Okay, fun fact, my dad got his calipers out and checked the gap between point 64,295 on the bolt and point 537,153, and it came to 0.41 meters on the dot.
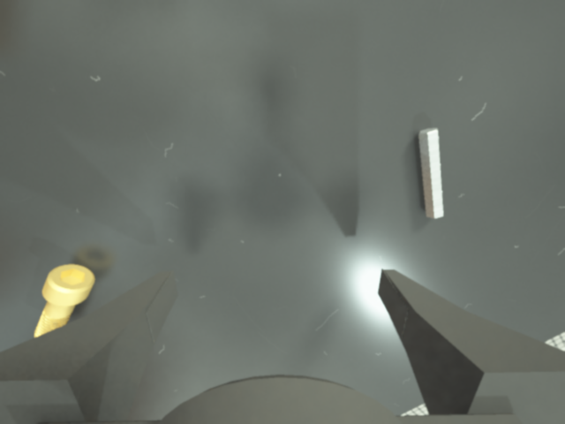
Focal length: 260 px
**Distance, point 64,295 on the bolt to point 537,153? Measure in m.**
It's 0.41 meters, as stated.

